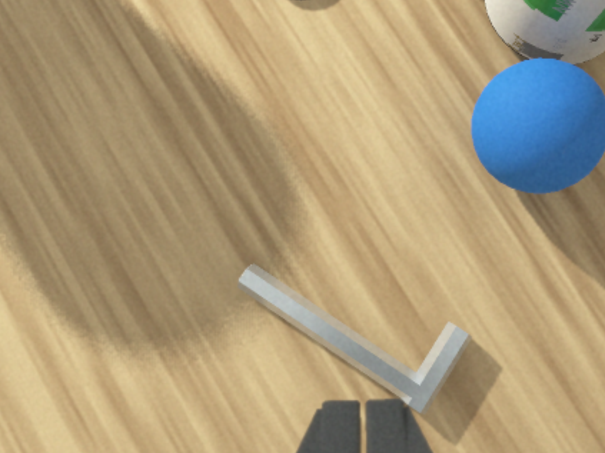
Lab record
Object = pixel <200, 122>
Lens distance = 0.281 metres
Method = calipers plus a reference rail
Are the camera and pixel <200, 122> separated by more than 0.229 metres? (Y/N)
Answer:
Y
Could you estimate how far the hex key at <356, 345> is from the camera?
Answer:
0.251 metres
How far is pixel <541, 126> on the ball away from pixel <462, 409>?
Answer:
0.134 metres
